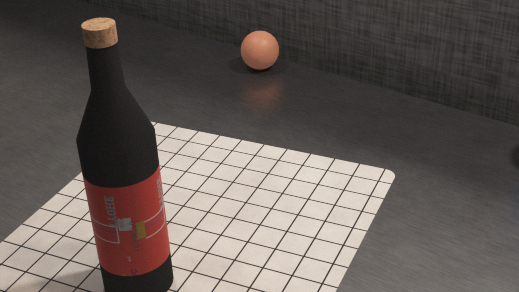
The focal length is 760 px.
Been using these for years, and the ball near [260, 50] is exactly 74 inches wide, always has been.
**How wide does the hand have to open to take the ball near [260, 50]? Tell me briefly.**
About 2.5 inches, going by the photo. Is 74 inches a typo?

